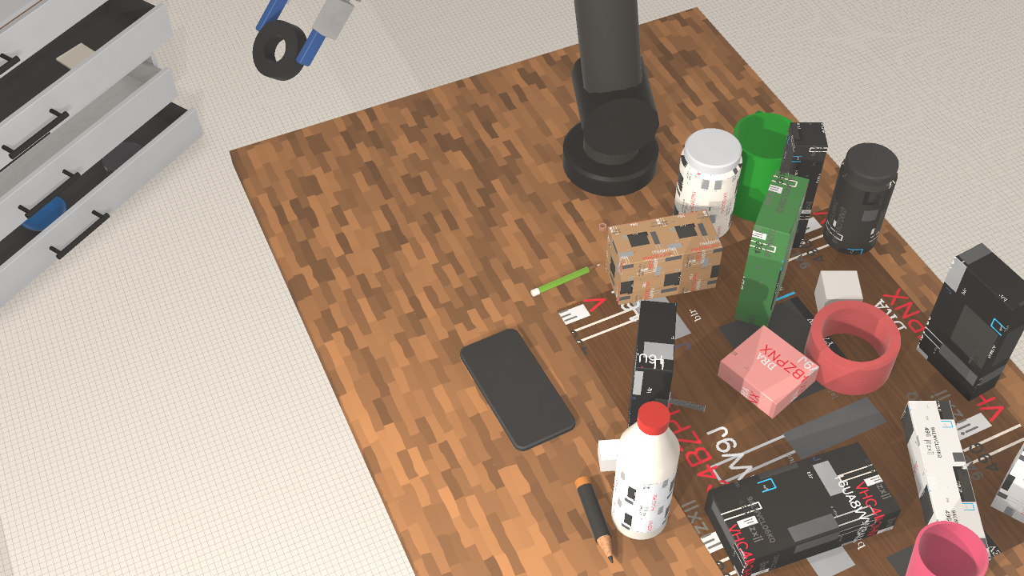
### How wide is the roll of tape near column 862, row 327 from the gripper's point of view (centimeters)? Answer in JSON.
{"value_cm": 10}

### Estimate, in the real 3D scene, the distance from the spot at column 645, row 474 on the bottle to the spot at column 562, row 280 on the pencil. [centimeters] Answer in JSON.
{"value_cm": 37}

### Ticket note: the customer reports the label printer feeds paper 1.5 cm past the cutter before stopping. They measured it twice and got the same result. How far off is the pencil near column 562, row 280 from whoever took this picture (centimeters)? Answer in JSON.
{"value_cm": 148}

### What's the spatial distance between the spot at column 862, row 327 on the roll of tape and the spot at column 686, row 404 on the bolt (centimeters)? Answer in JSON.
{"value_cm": 24}

